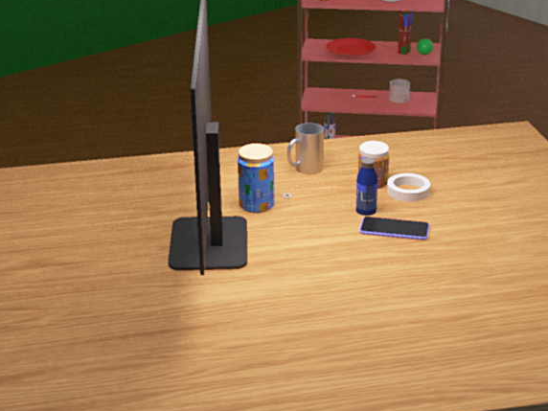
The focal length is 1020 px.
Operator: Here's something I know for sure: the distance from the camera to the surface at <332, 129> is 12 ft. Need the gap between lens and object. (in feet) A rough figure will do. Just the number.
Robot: 12
